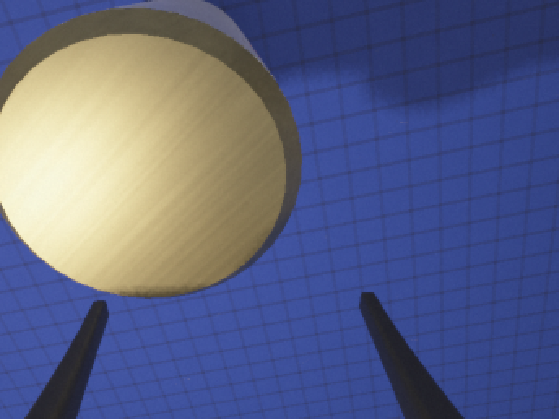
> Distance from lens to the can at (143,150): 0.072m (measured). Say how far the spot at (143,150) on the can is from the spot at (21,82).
~0.025m.
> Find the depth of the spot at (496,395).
~0.338m.
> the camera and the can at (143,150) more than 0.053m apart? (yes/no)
Yes.
